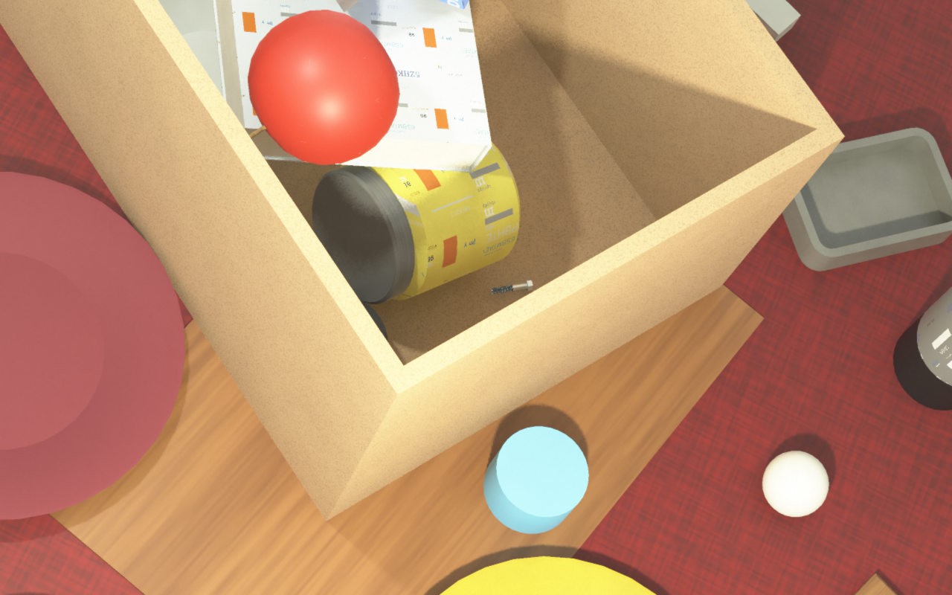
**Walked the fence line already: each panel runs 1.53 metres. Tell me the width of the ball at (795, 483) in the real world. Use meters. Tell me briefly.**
0.04 metres, roughly.

